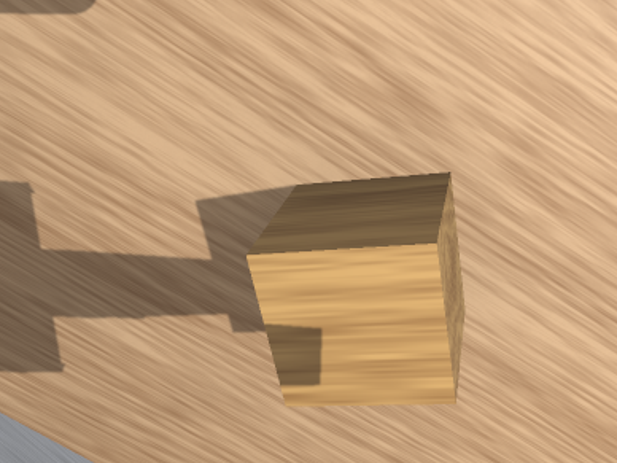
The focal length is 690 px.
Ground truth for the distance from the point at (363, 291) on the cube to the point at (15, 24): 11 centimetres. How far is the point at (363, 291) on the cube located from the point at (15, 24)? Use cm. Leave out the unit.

11

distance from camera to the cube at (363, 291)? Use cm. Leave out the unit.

14.1

